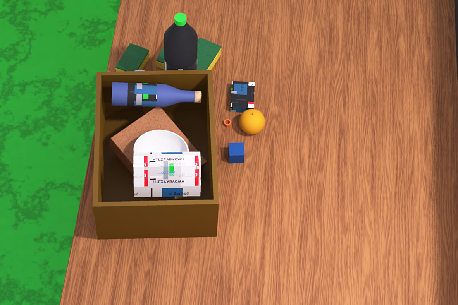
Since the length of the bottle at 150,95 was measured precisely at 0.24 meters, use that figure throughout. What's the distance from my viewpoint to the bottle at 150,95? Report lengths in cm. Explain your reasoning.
True size ~ 24.0 cm (as stated)
Endpoints: (112, 93), (201, 96)
Size in the image = sqrt((201 - 112)**2 + (96 - 93)**2) = 89 px
Focal length ~ 980 px
Distance = focal length * true size / size in the image = 980 * 24.0 / 89 = 264.3 cm
